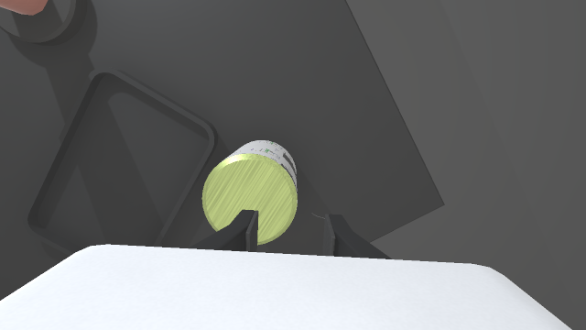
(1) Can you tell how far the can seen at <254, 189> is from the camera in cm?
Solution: 24.3 cm
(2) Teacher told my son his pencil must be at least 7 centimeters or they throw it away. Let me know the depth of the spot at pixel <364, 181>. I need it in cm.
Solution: 35.4 cm
